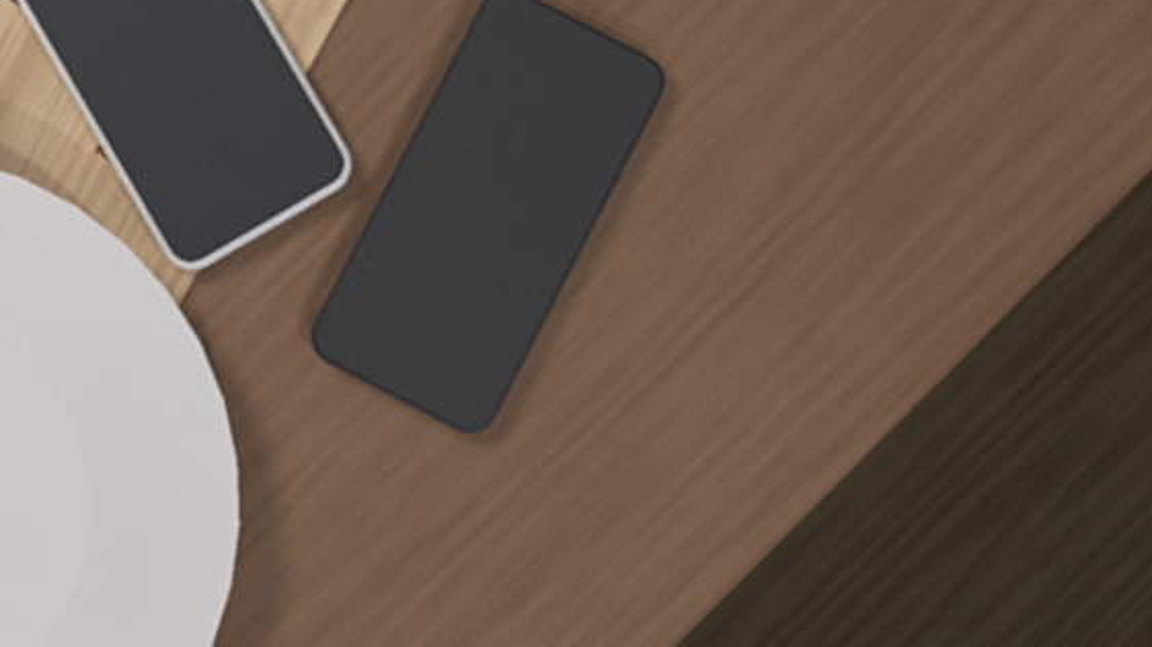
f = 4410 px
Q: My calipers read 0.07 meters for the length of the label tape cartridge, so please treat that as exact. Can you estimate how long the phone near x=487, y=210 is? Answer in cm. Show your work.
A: Distance from the camera ≈ 155.0 cm
Edge pixels: (392, 394), (584, 24)
Span in the image = √((584 − 392)² + (394 − 24)²) = 417 px
True span = distance from the camera × span in the image / focal length = 155.0 × 417 / 4410 = 14.7 cm
